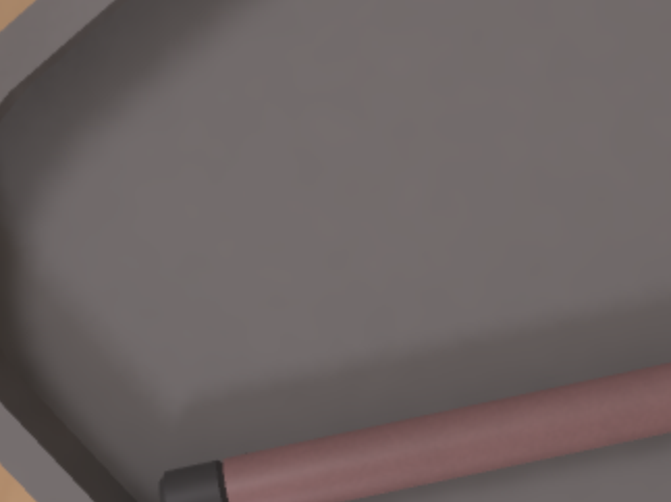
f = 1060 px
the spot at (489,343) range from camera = 0.155 m.
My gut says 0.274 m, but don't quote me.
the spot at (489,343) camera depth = 0.155 m.
